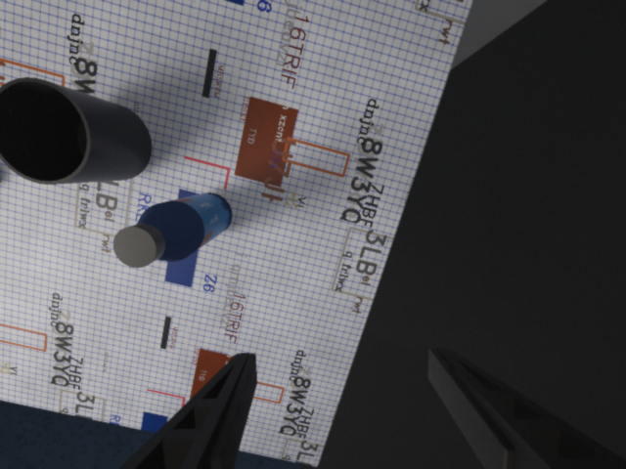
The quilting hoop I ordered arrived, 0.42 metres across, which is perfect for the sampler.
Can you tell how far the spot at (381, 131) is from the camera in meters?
0.333 metres.
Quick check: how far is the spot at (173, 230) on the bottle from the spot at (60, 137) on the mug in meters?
0.206 metres.
